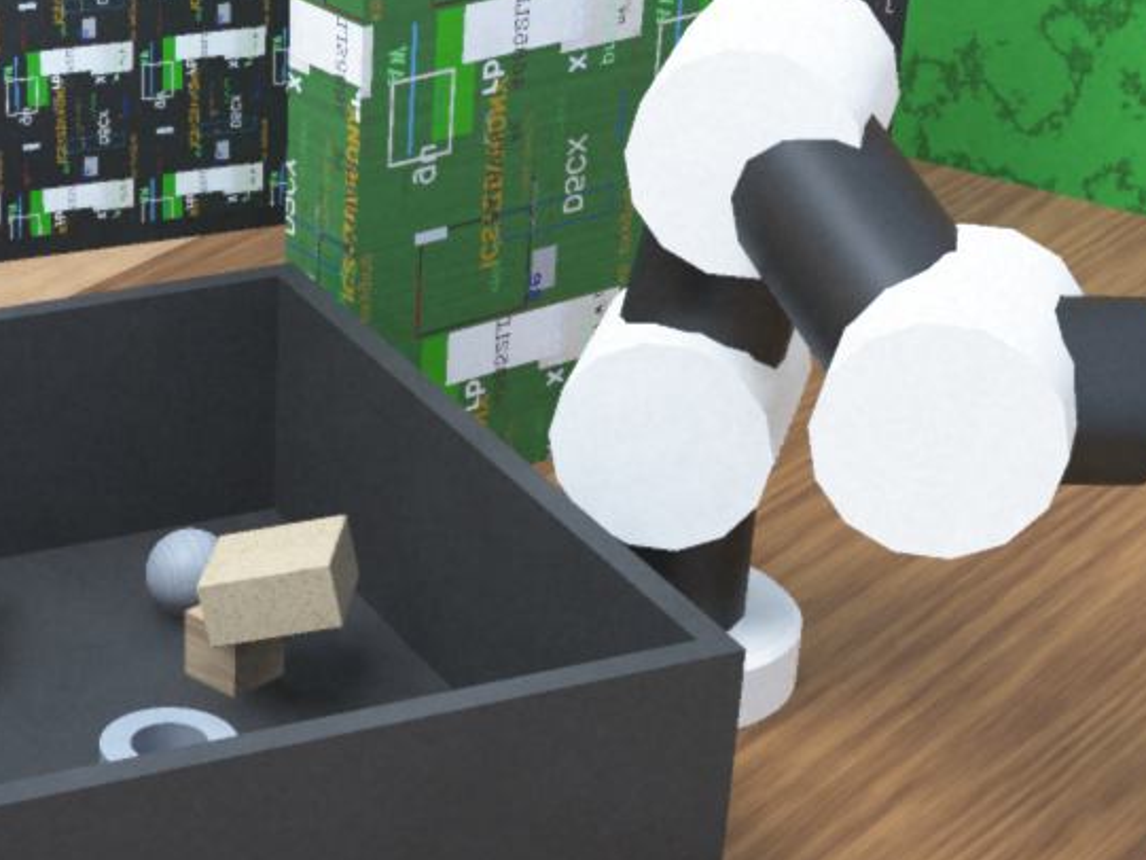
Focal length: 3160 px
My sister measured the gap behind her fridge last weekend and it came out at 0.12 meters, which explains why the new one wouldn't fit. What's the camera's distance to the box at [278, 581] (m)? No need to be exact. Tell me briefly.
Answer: The depth at the box at [278, 581] is 1.3 meters.
